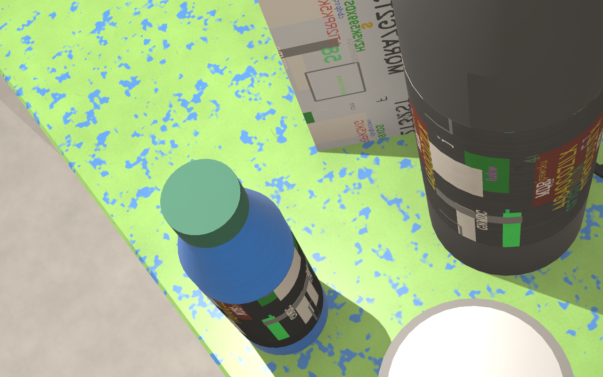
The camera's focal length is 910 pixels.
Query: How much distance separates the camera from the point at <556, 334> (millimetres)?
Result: 423 mm
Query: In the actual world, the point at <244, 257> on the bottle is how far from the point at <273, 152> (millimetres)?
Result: 156 mm
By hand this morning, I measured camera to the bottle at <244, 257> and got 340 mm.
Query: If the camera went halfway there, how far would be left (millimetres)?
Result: 170 mm
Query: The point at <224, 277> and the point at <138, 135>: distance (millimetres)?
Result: 186 mm
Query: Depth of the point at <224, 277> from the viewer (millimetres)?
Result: 345 mm
